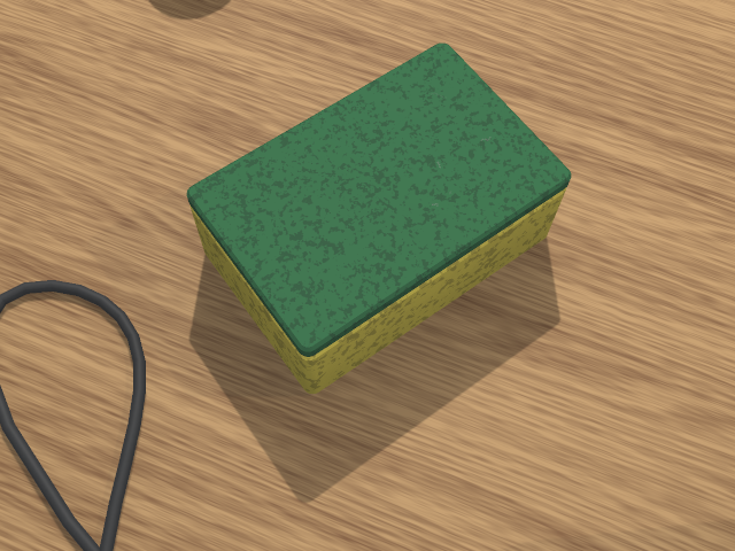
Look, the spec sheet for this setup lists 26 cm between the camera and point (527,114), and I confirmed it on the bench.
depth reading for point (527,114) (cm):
26
